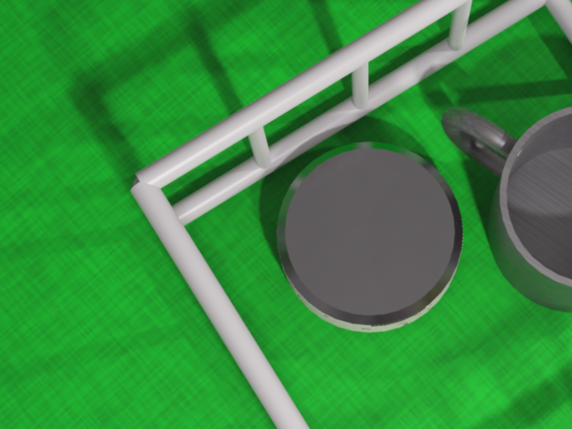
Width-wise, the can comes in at 84mm.
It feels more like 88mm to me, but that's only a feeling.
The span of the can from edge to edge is 84mm.
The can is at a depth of 771mm.
